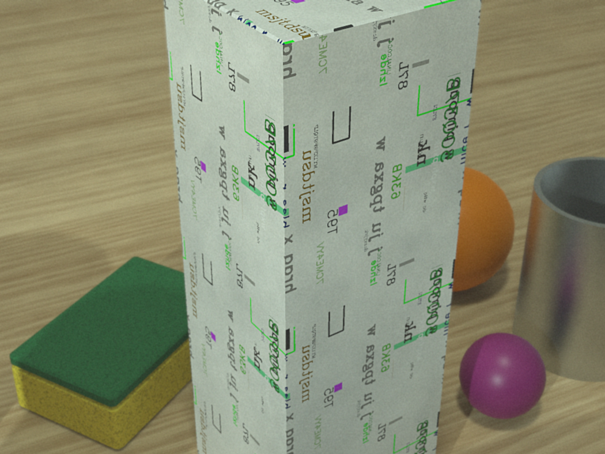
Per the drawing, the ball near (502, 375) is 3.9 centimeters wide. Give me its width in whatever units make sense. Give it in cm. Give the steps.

True size = 3.9 cm (given)
So the width is 3.9 cm.
